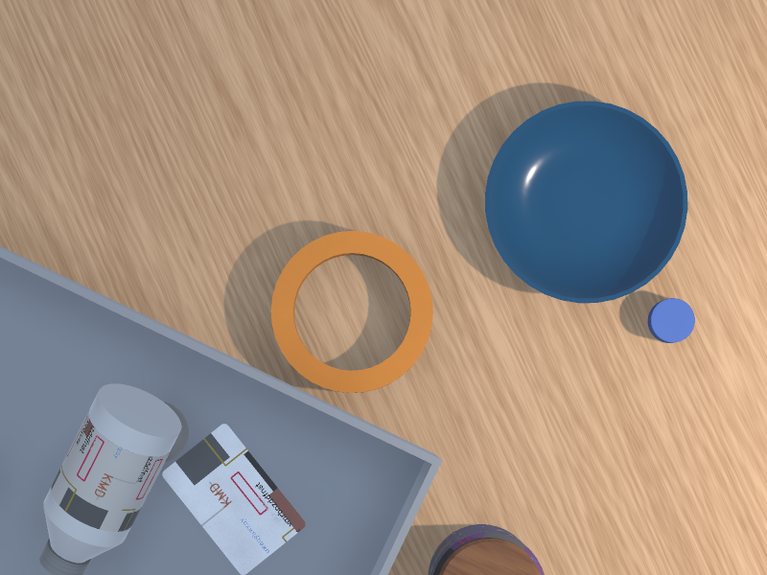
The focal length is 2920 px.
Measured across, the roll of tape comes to 0.1 m.
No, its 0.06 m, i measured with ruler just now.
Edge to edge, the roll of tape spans 0.06 m.
